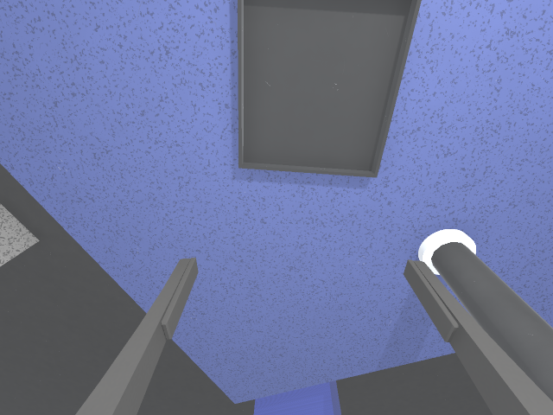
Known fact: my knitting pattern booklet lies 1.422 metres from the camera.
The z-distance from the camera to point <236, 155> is 0.405 metres.
